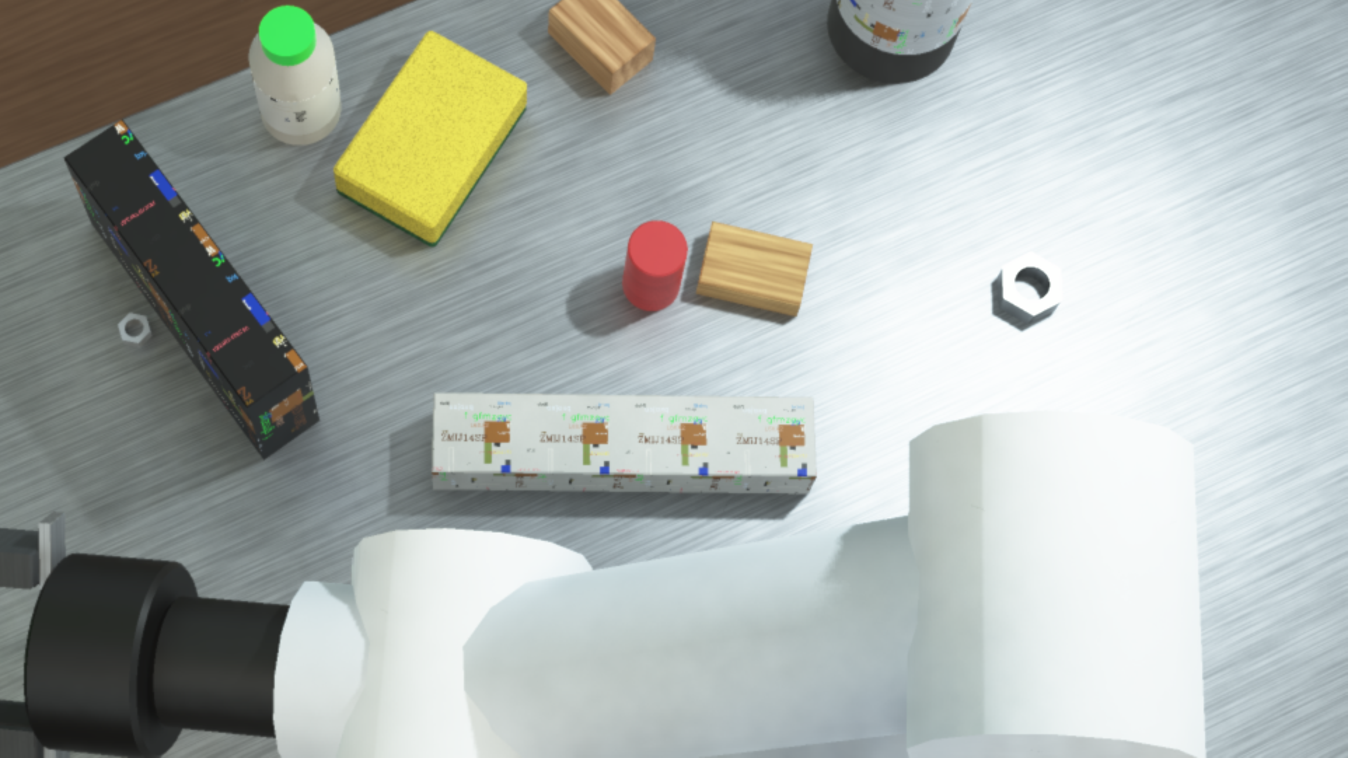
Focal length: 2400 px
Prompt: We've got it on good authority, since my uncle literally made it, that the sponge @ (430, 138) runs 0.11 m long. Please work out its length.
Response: 0.11 m

